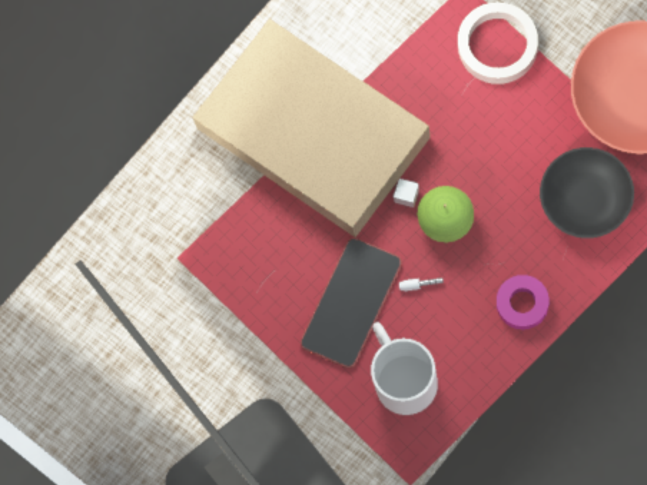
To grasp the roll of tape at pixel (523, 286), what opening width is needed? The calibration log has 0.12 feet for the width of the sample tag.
0.2 feet.
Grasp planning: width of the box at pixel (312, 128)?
0.5 feet.
